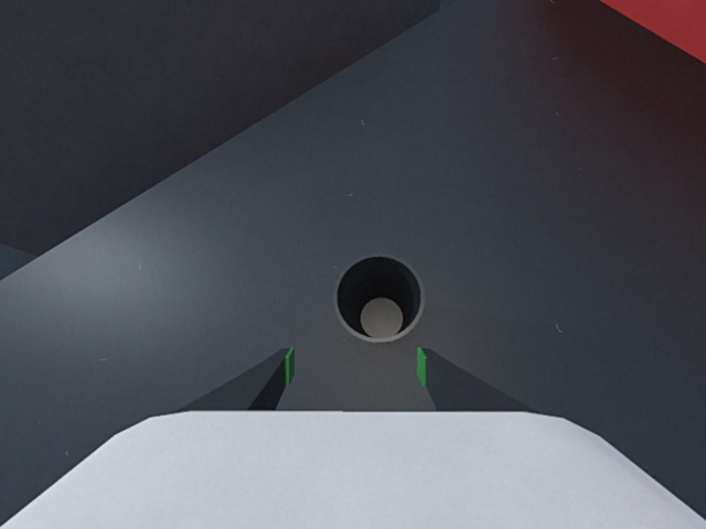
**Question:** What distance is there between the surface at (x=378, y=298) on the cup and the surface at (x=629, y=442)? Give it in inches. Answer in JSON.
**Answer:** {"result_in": 10}

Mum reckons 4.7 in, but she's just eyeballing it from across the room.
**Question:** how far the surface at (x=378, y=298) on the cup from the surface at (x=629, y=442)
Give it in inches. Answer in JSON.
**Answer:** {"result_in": 10}

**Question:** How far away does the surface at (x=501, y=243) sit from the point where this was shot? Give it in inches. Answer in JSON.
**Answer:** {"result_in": 14.2}

